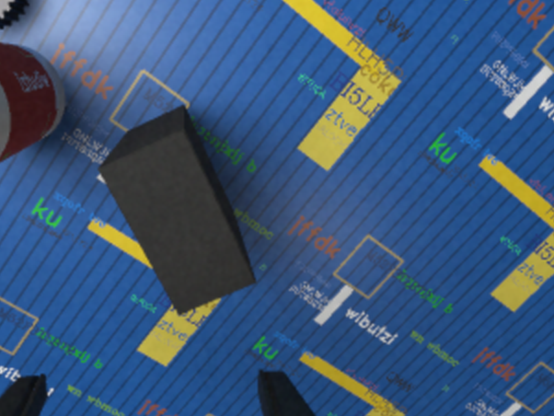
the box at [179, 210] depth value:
171 millimetres.
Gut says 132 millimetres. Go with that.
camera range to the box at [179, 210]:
171 millimetres.
